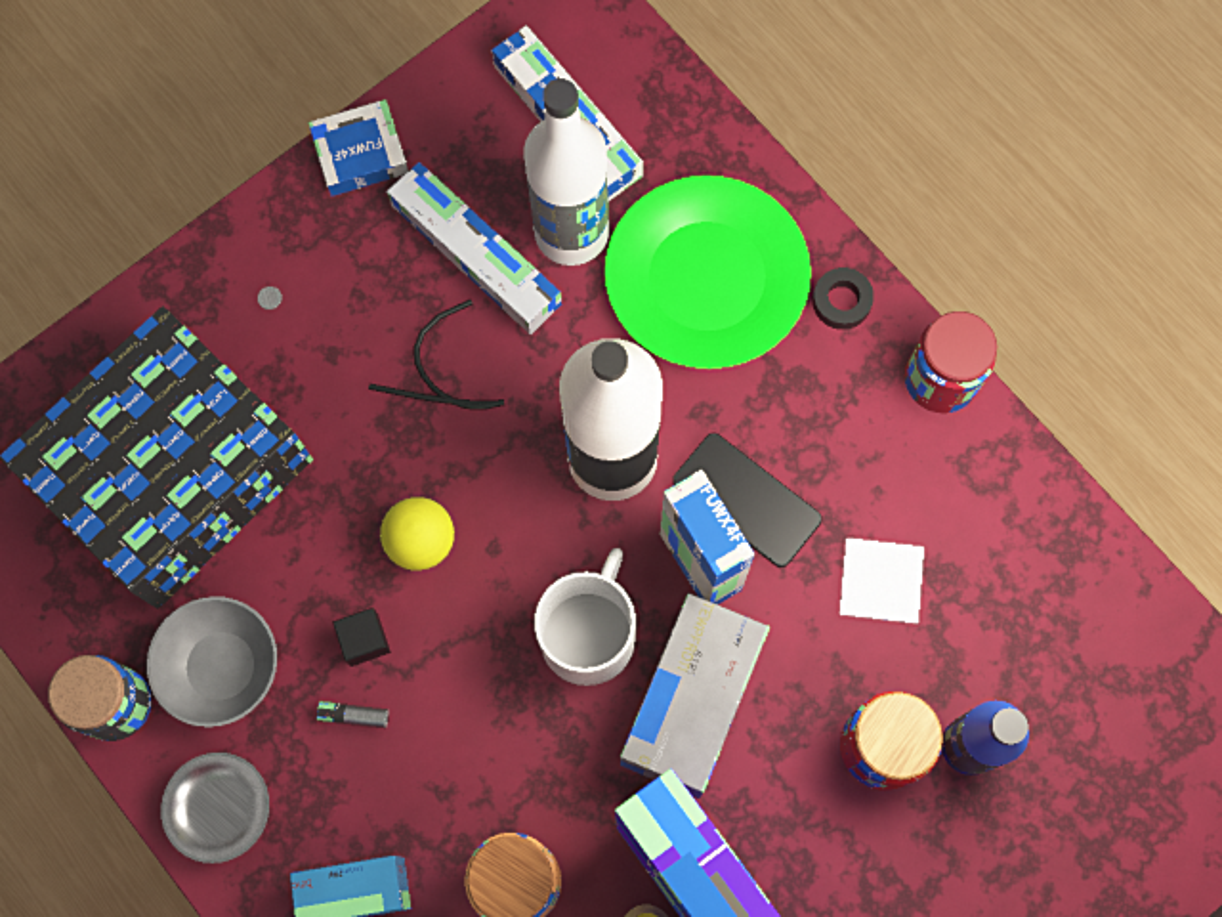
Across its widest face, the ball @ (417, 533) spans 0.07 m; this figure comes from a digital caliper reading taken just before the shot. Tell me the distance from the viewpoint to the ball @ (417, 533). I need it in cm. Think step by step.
Physical span = 7.0 cm, as given
Edges: (380, 533), (453, 533)
Apparent span = 453 - 380 = 73 px
Focal length ≈ 1700 px
Depth = focal length * physical span / apparent span = 1700 * 7.0 / 73 = 163.0 cm
